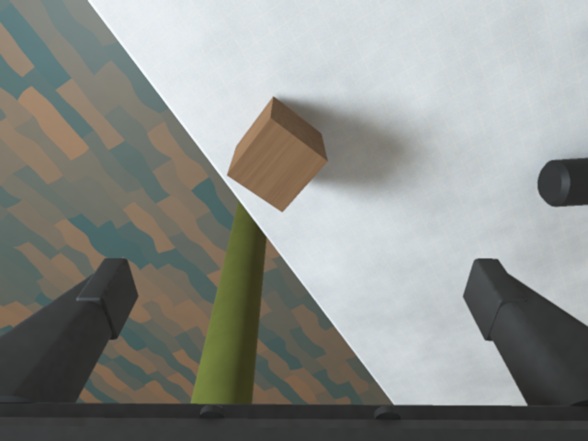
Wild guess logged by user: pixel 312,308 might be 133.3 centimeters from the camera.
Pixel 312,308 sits 135.3 centimeters from the camera.
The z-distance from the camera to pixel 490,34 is 21.5 centimeters.
